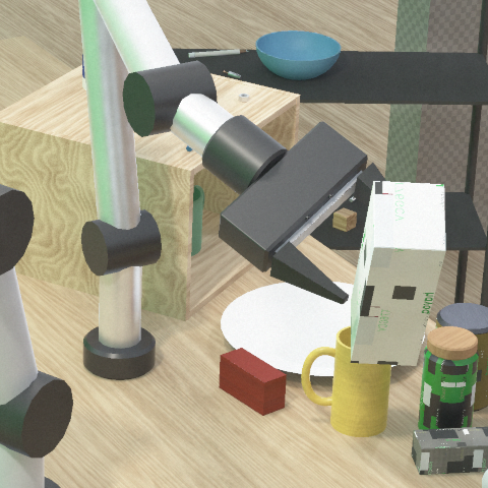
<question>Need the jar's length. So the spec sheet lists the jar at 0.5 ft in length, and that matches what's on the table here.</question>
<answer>0.5 ft.</answer>
